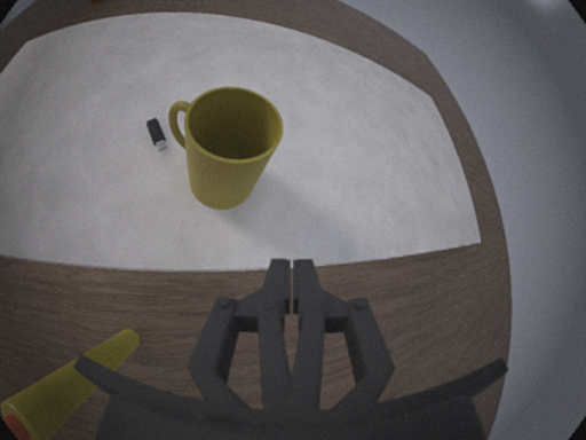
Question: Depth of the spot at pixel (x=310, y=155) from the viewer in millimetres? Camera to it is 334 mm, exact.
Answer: It's 334 millimeters.

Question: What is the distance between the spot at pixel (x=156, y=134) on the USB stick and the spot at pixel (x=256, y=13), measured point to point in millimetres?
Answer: Straight line: 2464 millimeters.

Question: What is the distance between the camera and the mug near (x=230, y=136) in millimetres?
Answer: The camera is 248 millimeters from the mug near (x=230, y=136).

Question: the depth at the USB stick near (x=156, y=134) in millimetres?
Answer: It's 240 millimeters away.

